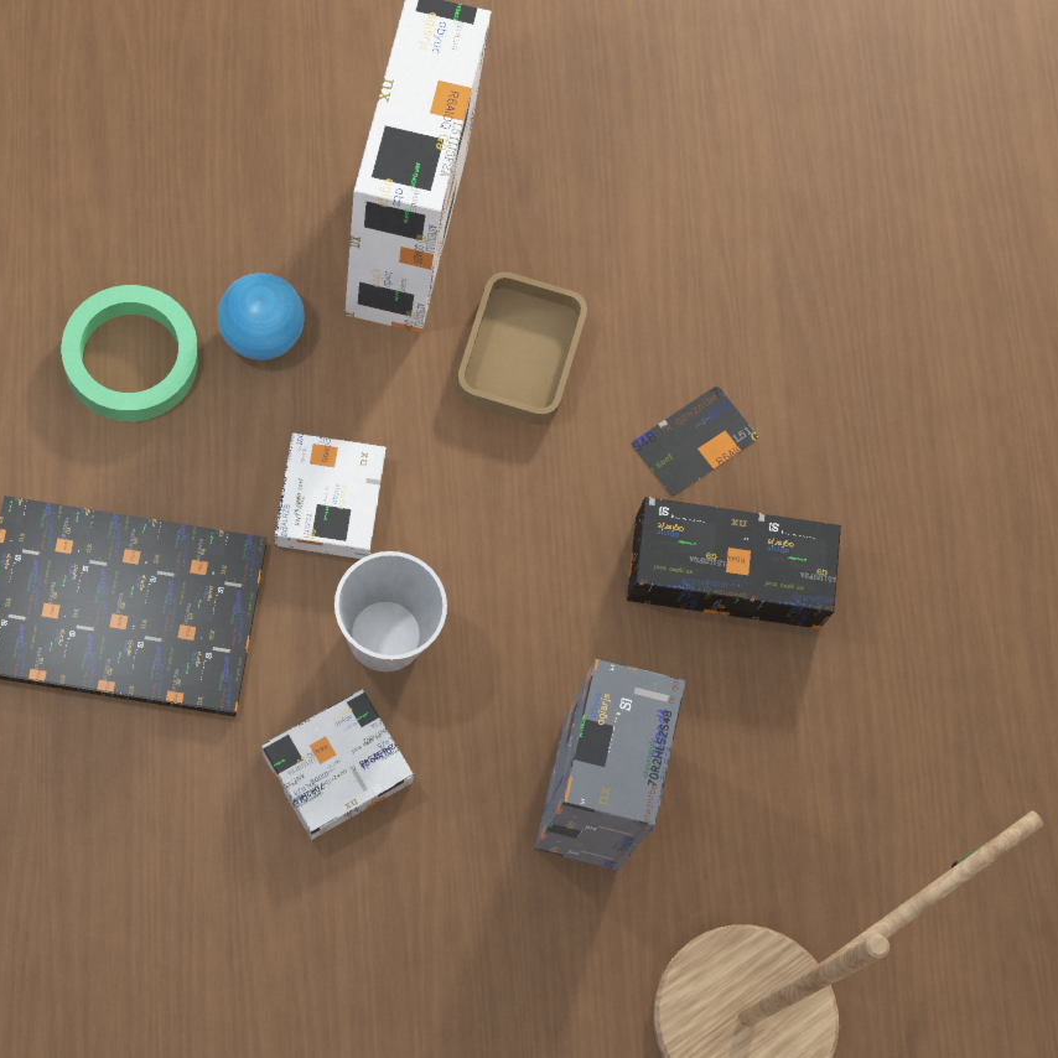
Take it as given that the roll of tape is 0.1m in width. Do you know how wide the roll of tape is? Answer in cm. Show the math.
Actual size ~ 10.0 cm, as given
There's nothing to calculate: the width is 10.0 cm.
